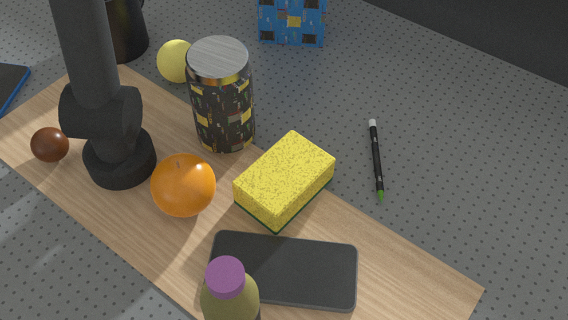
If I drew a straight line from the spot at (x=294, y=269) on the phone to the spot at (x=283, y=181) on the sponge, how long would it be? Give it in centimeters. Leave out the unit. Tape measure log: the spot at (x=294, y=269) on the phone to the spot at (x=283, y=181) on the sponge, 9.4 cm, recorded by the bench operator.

9.4

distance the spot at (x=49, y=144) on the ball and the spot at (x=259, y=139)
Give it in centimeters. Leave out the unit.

24.6

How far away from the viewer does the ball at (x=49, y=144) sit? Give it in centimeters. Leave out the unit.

58.9

